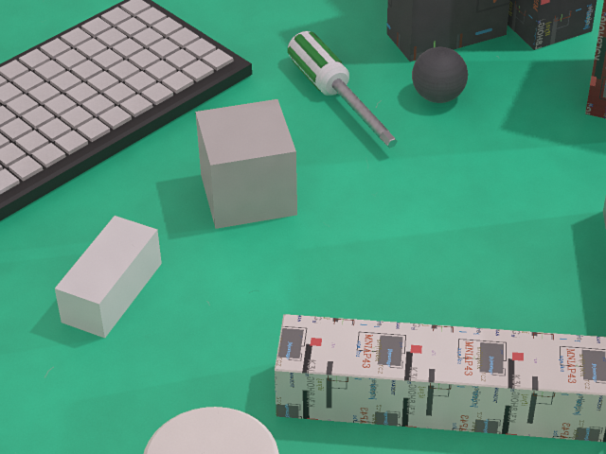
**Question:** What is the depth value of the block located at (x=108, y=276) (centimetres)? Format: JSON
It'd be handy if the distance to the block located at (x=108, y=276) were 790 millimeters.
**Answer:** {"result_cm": 82.8}

